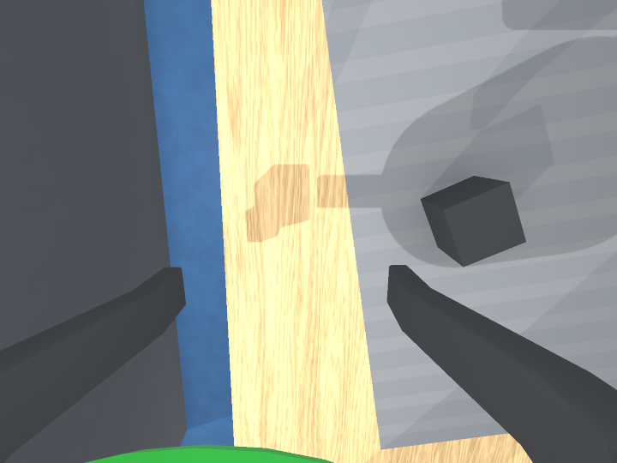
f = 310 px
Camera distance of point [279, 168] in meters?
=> 0.196
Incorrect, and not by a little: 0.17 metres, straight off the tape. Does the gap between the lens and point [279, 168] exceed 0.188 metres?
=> no
